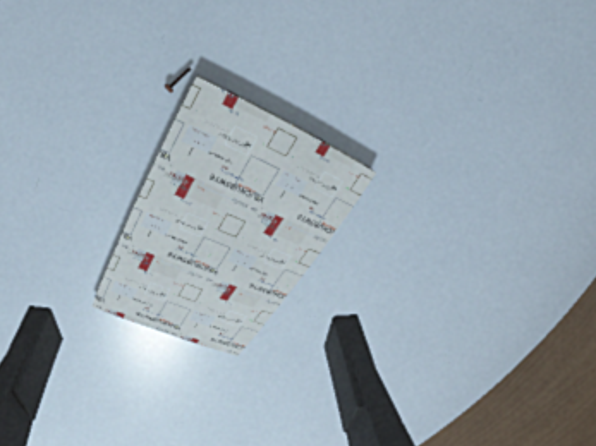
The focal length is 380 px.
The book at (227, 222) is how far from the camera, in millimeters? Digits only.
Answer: 283
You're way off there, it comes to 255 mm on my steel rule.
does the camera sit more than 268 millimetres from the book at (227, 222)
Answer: No
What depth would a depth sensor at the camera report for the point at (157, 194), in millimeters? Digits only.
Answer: 234
